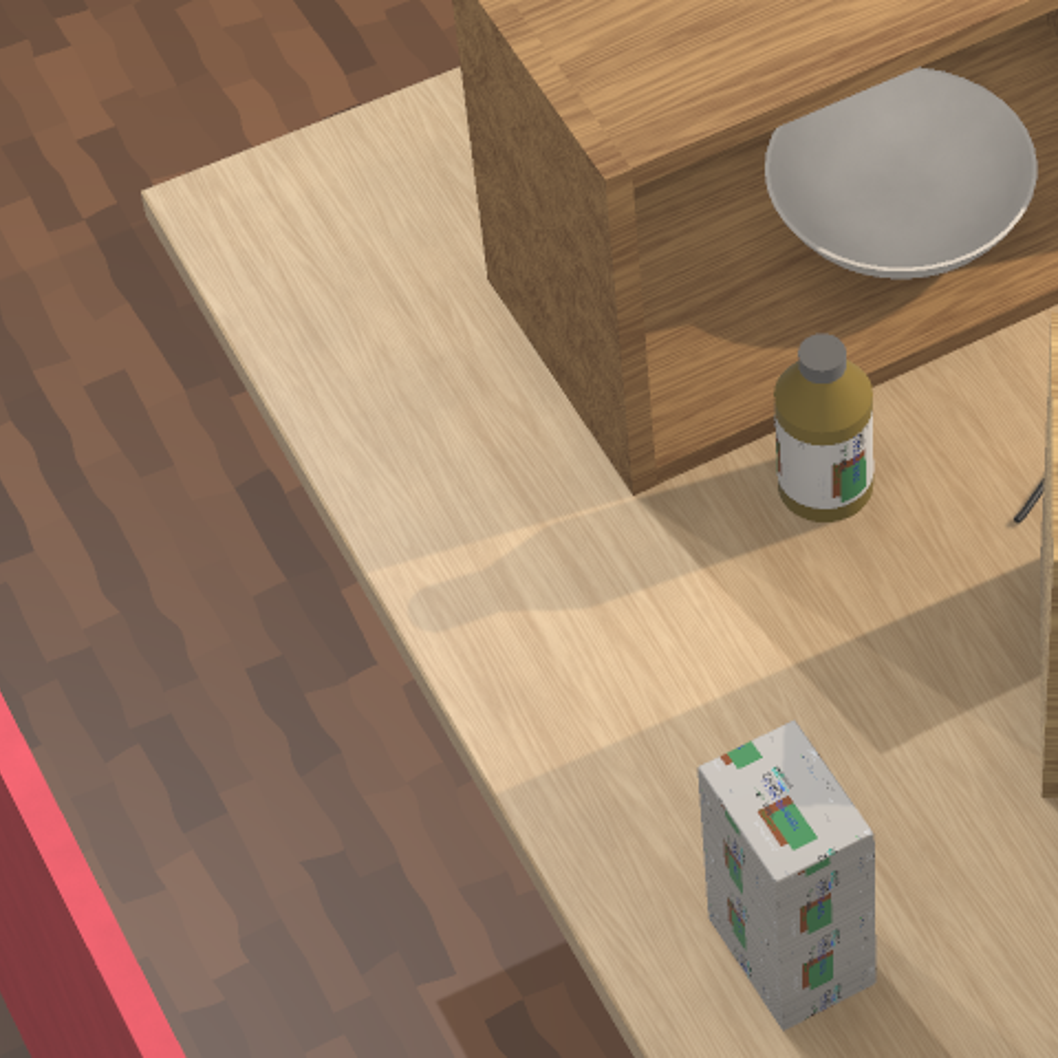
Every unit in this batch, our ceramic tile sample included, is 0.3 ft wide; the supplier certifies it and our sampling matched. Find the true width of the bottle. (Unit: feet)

Approximately 0.2 ft

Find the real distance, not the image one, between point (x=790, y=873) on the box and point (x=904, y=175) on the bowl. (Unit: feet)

Approximately 2.2 ft

